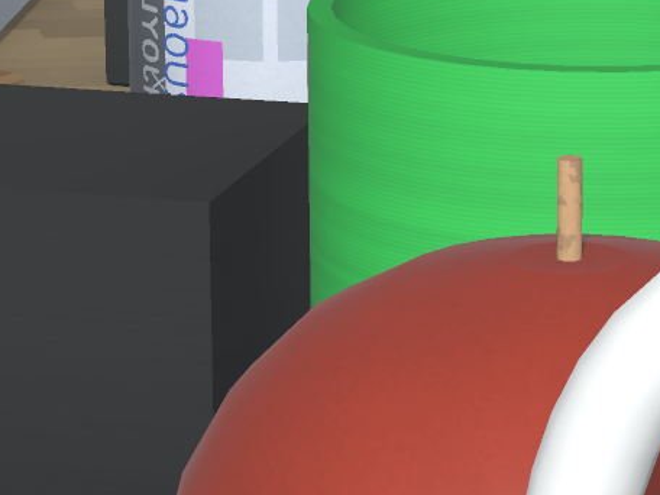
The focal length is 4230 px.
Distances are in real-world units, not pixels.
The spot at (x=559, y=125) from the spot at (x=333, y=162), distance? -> 3.5 cm
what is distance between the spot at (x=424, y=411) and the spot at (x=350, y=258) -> 11.2 cm
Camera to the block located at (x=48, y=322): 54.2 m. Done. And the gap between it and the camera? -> That 54.2 m doesn't fit this picture. I'd estimate 54.2 cm.
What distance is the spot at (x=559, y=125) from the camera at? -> 48.8 cm
